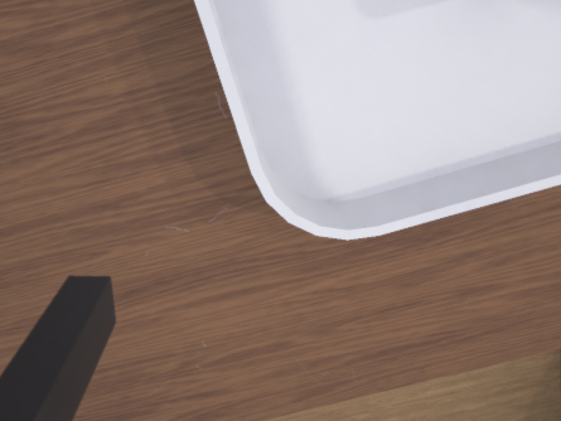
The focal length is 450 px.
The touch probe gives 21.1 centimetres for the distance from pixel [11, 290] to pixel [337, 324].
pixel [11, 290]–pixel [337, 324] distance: 21.1 centimetres
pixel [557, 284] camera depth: 31.8 centimetres
